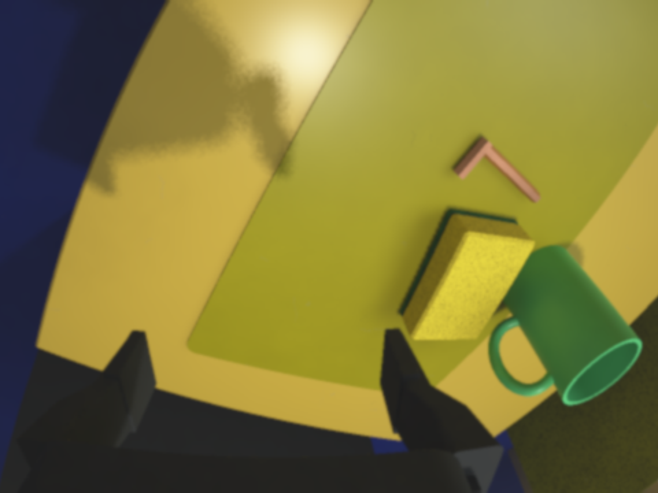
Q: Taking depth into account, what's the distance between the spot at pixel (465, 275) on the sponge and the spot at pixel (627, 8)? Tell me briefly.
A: Looks like 0.22 metres.
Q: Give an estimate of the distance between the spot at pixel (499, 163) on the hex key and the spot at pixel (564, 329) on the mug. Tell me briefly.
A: Estimated: 0.125 metres.
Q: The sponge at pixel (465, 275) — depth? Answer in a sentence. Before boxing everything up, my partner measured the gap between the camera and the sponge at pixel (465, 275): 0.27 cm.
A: 0.27 cm can't be right. It looks like about 0.273 metres.
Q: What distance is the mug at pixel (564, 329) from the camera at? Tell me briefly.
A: Maybe 0.266 metres.
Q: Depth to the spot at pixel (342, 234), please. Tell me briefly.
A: Estimated at 0.271 metres.
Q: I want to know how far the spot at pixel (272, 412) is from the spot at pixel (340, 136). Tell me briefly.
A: About 0.279 metres apart.
